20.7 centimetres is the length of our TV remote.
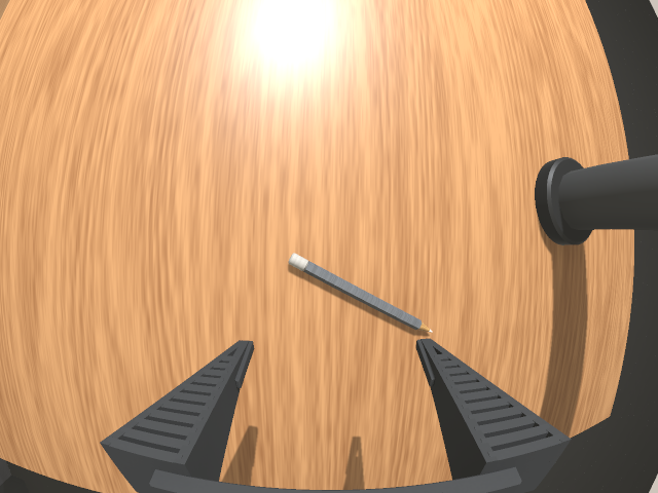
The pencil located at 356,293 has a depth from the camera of 23.1 centimetres.
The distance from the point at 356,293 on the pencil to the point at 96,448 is 26.8 centimetres.
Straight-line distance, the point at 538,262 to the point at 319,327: 21.8 centimetres.
